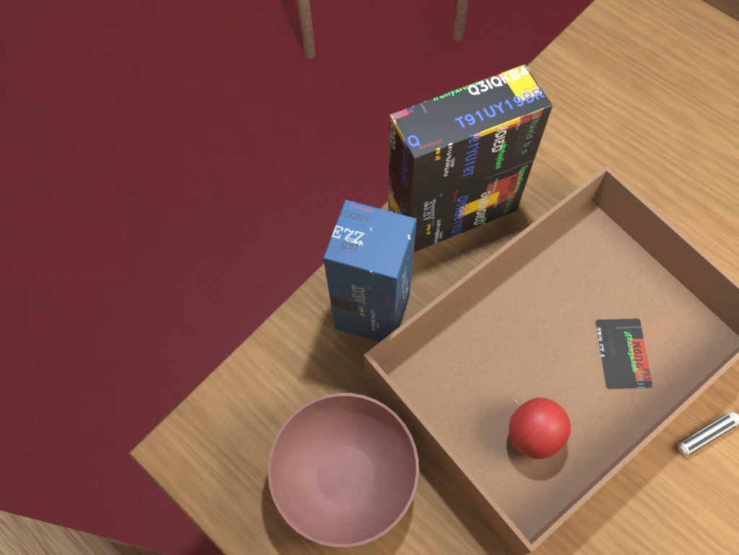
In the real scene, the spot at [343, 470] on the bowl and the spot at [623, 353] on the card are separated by 0.357 metres, point to point.
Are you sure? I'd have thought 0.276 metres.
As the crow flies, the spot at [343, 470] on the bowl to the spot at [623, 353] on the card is 0.357 metres.
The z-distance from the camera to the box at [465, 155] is 0.77 metres.
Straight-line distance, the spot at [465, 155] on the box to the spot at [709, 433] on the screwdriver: 0.413 metres.
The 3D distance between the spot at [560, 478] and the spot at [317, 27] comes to 1.427 metres.
